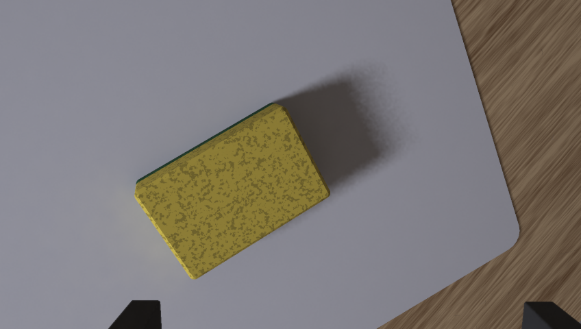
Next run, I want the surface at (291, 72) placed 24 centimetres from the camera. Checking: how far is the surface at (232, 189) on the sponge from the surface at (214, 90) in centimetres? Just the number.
6
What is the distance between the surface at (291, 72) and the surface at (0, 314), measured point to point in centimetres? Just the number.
22.1
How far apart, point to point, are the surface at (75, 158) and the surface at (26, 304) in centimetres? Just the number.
9.2
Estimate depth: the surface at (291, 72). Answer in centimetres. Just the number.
28.9
